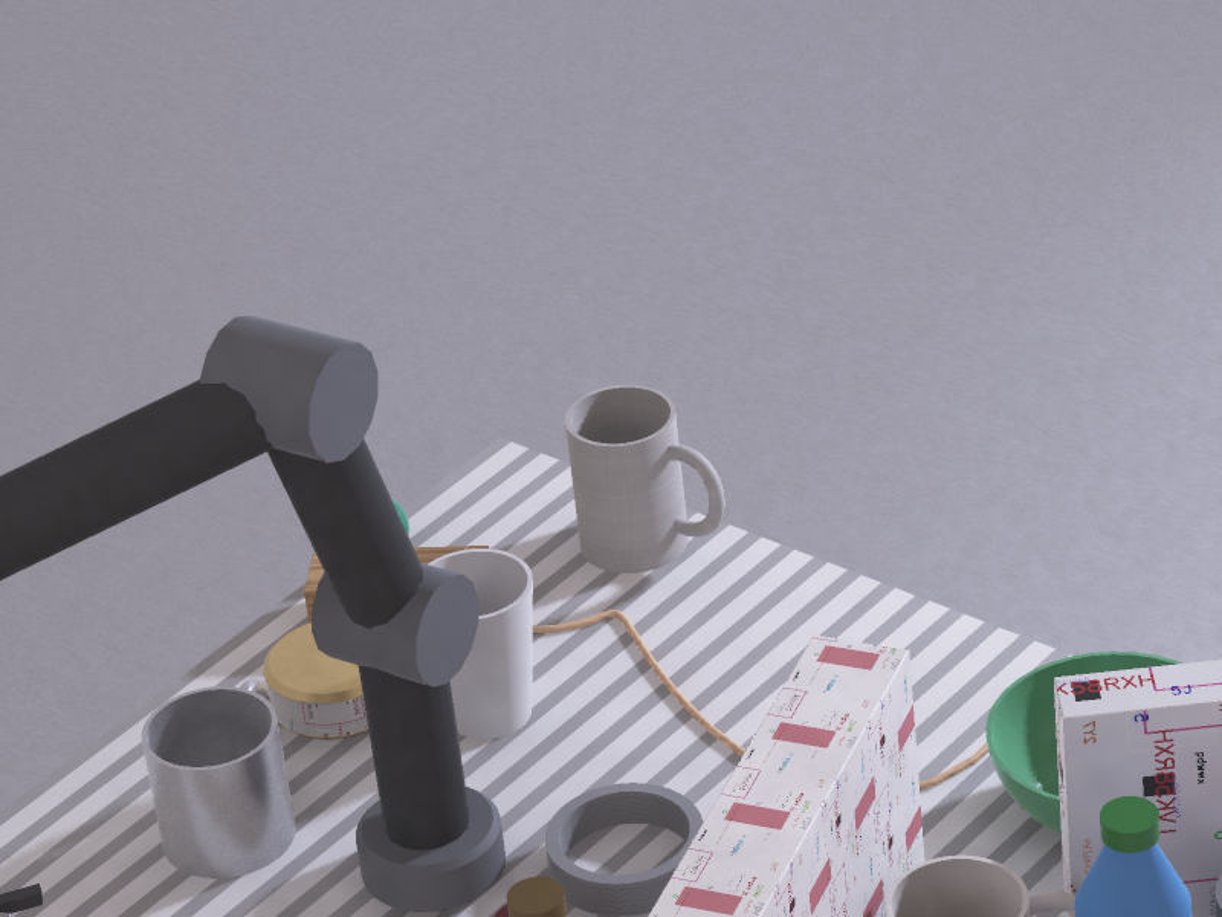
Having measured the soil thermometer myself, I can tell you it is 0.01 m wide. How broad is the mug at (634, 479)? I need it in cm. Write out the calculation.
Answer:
Depth ≈ 274.5 cm
Endpoints: (572, 485), (713, 468)
Size in the image = √((713 − 572)² + (485 − 468)²) = 142 px
Focal length ≈ 4390 px
Physical size = depth × size in the image ÷ focal length = 274.5 × 142 ÷ 4390 = 8.9 cm
